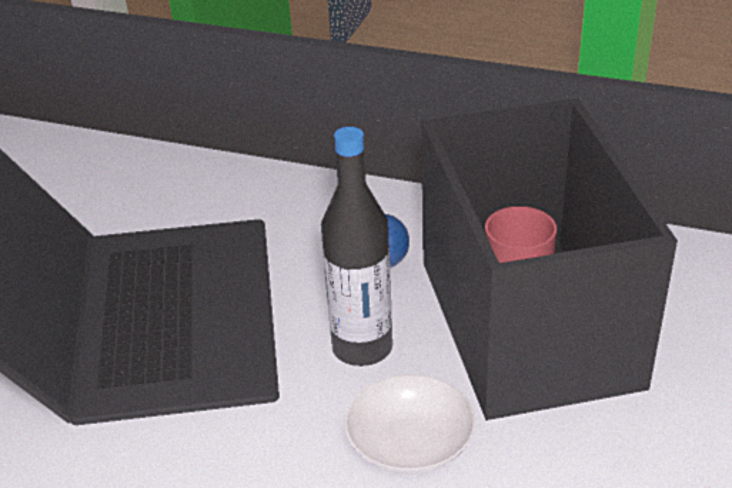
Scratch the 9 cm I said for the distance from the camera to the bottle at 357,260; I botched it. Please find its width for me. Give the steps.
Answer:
Distance ~ 120.8 cm
Opposite edges: (322, 249), (388, 244)
Size in pixels = sqrt((388 - 322)**2 + (249 - 244)**2) = 66 px
Focal length ~ 1080 px
Real size = distance * size in pixels / focal length = 120.8 * 66 / 1080 = 7.4 cm
